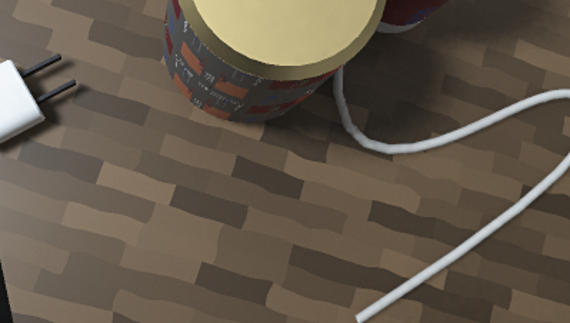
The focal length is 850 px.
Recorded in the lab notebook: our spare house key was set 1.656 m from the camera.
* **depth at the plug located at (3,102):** 0.353 m
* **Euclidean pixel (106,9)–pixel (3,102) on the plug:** 0.063 m
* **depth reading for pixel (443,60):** 0.407 m
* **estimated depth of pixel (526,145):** 0.41 m
